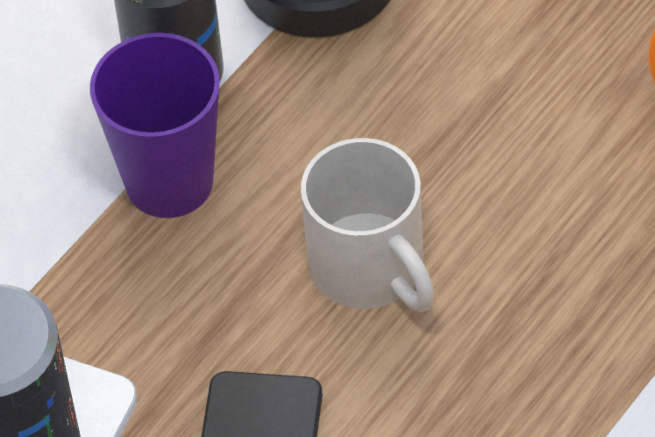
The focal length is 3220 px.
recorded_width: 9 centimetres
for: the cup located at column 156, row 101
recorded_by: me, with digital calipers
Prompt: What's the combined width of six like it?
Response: 54 centimetres

